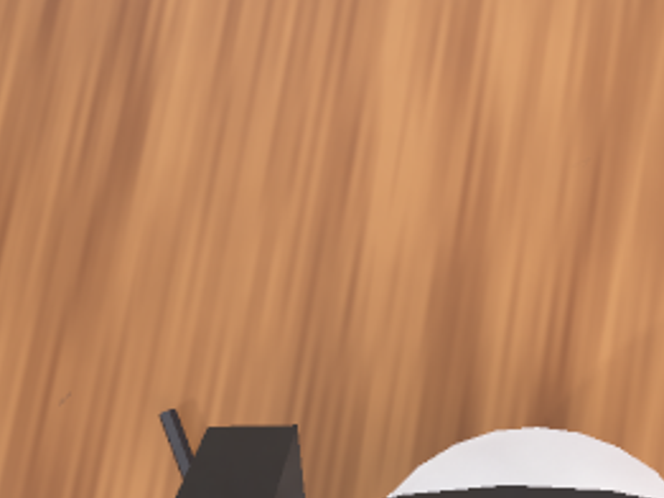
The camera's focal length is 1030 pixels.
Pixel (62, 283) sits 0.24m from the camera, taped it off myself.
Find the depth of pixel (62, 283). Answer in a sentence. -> Pixel (62, 283) sits 0.24m from the camera.
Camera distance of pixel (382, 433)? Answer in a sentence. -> The distance between the lens and pixel (382, 433) is 0.22m.
